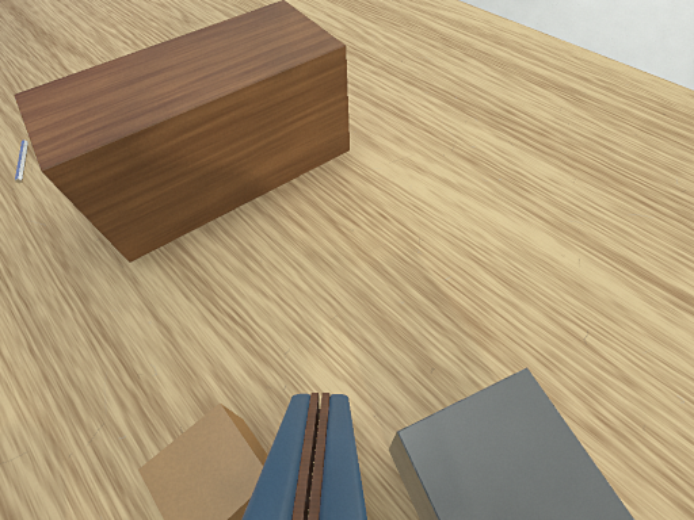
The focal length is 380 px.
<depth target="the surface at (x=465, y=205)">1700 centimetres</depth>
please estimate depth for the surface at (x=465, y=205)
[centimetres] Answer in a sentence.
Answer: It looks closer to 17.1 centimetres, so I'd double-check that 1700 centimetres.
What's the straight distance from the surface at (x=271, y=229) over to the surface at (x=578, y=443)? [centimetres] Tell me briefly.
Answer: Somewhere around 13 centimetres.
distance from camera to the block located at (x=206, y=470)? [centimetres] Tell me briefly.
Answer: Around 9.6 centimetres.
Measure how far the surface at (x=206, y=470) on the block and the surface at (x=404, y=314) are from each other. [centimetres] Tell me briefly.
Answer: 8.1 centimetres or so.
